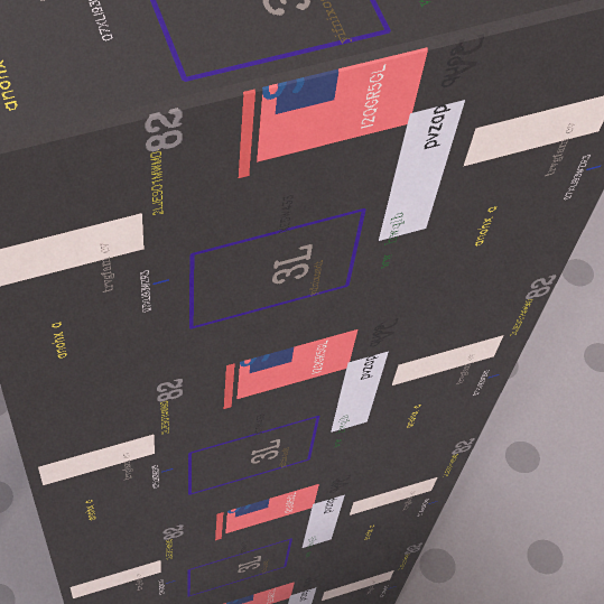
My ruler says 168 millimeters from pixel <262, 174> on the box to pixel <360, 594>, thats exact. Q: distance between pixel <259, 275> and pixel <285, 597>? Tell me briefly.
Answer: From pixel <259, 275> to pixel <285, 597> it is 131 millimeters.
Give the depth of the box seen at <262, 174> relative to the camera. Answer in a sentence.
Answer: The z-distance from the camera to the box seen at <262, 174> is 121 millimeters.
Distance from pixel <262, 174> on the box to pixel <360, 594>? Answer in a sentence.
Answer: Measured point to point, pixel <262, 174> on the box and pixel <360, 594> are 168 millimeters apart.
